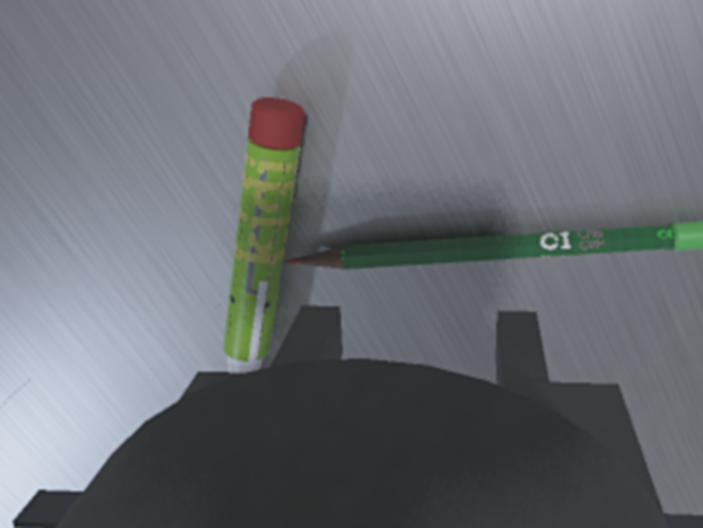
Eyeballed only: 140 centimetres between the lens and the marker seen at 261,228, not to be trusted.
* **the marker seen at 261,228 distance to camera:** 18 centimetres
